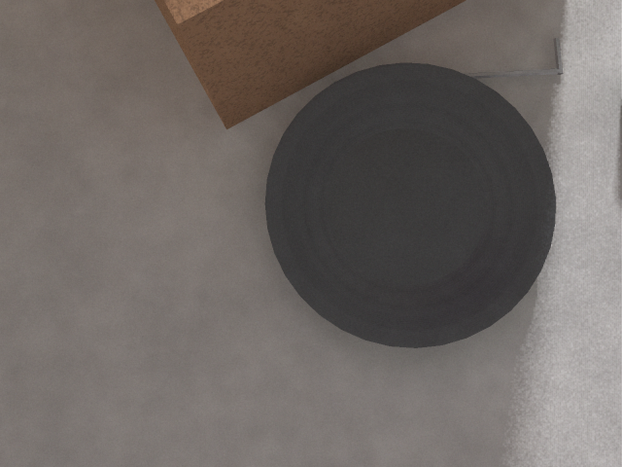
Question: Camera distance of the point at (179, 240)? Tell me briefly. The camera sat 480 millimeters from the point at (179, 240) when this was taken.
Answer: 480 millimeters, going by the figure you gave.

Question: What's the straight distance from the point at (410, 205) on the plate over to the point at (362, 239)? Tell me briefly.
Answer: 43 millimeters

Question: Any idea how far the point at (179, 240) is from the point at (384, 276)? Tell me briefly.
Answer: I get 149 millimeters.

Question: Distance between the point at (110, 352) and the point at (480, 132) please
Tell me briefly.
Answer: It comes to 305 millimeters.

